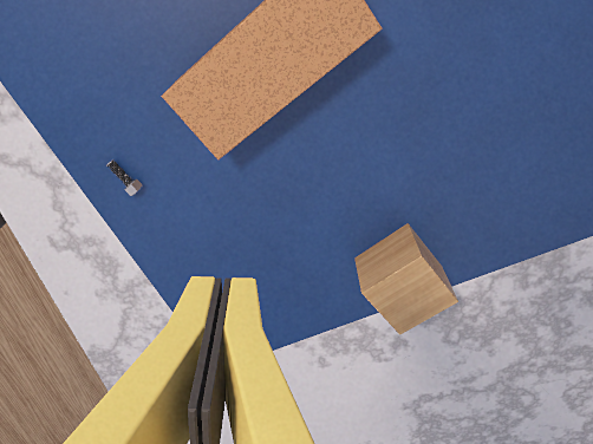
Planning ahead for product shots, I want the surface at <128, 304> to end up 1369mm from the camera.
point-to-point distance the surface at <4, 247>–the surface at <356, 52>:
1309mm
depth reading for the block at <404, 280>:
368mm
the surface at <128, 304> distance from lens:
442mm
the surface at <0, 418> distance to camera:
1642mm
